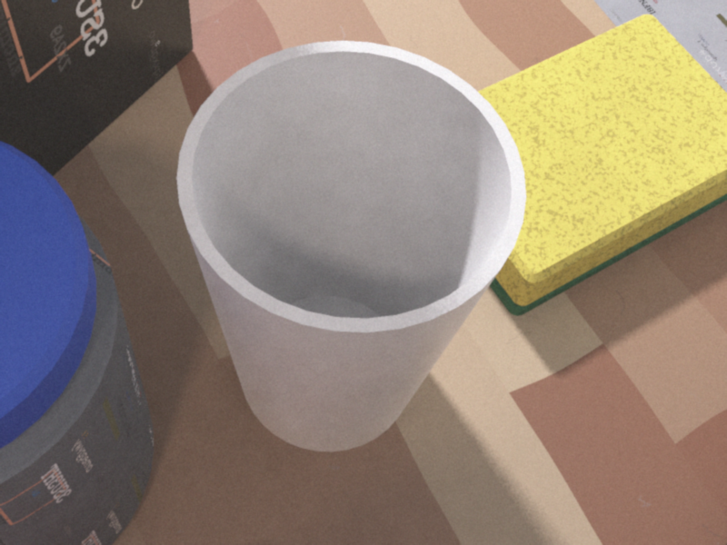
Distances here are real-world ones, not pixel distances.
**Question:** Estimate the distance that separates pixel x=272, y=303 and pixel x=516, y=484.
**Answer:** 124 millimetres.

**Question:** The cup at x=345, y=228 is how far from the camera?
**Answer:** 280 millimetres.

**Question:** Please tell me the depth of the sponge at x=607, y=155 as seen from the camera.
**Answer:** 316 millimetres.

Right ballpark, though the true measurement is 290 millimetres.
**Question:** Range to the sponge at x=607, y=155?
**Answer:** 290 millimetres.

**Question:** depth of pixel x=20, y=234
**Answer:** 177 millimetres.

